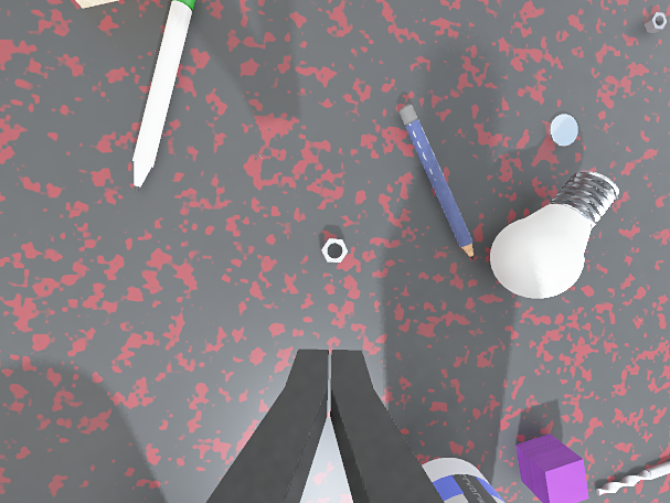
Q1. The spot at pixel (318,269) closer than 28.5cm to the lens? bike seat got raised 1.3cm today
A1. Yes.

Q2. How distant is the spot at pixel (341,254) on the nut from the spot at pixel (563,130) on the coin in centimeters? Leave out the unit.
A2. 15.9

